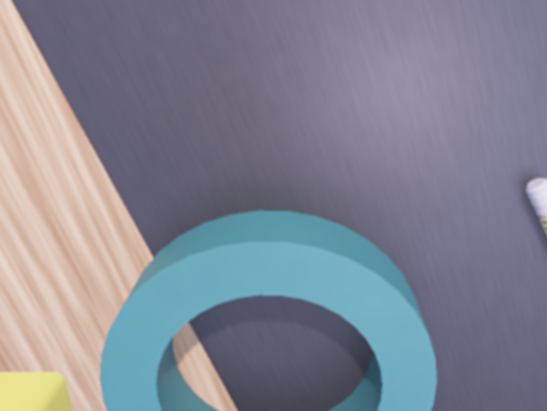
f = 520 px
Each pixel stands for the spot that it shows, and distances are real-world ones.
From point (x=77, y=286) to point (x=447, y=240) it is 132 mm.
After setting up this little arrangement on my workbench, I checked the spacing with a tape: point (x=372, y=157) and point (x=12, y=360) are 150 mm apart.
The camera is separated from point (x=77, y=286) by 186 mm.
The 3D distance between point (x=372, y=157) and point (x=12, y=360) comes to 150 mm.
